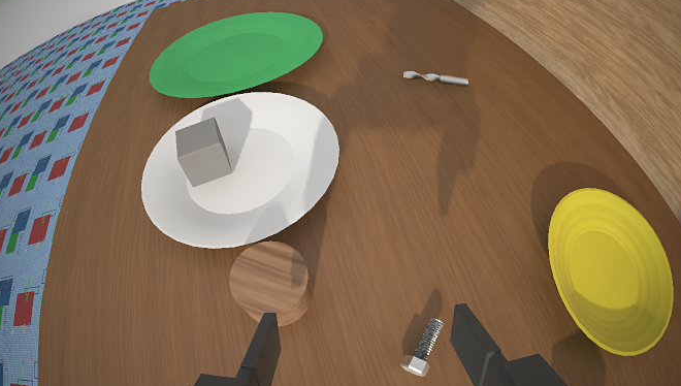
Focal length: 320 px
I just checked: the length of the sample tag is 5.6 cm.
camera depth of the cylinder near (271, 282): 19 cm
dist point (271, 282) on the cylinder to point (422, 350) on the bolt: 10 cm
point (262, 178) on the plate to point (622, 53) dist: 51 cm
